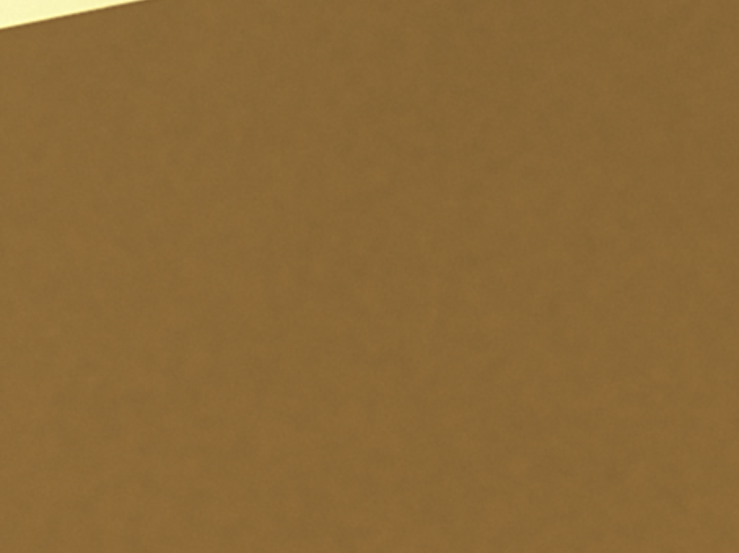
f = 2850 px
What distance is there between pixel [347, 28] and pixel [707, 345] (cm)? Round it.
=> 15
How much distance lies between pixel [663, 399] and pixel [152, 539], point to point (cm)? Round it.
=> 12
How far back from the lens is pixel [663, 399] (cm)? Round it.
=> 67
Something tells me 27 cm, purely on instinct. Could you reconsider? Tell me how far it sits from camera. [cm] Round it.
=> 67
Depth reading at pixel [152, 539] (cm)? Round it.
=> 64
